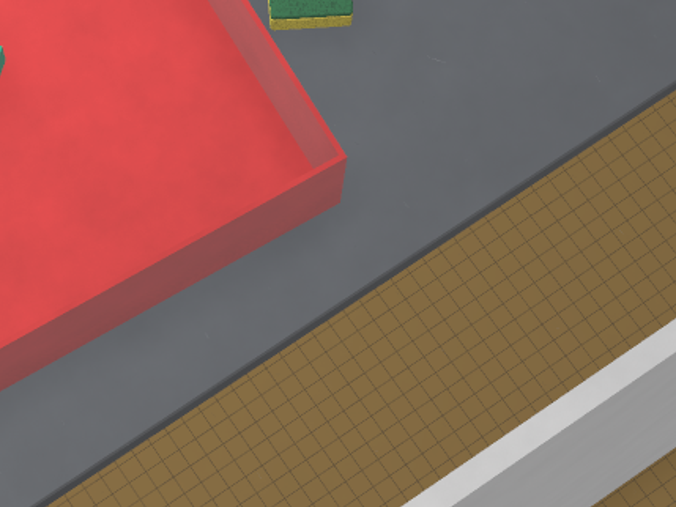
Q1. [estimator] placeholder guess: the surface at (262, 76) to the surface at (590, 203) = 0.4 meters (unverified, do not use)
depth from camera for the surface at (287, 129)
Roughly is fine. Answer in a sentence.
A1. The range from the camera to the surface at (287, 129) is 1.9 meters.

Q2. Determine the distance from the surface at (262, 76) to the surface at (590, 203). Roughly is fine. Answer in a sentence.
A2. From the surface at (262, 76) to the surface at (590, 203) it is 0.9 meters.

